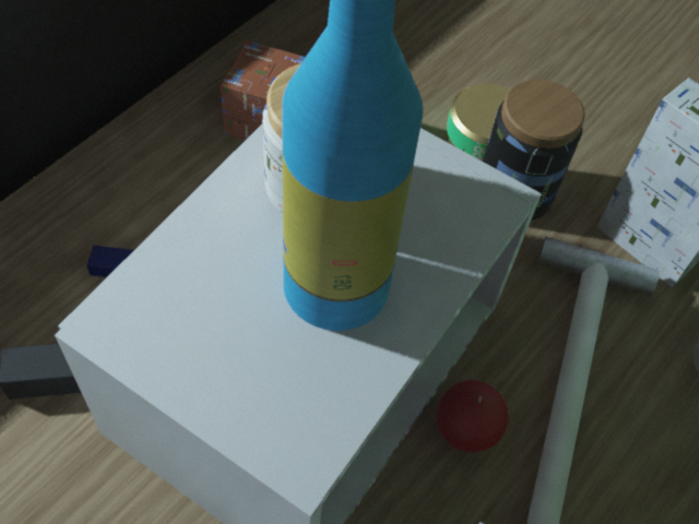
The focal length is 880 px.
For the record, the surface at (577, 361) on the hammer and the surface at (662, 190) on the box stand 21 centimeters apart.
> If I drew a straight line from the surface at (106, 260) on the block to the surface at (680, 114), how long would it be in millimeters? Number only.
631
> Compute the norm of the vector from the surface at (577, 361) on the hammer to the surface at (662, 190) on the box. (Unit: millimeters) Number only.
210
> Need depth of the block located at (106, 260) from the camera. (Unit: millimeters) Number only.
992
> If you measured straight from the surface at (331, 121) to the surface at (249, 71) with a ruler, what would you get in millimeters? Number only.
556
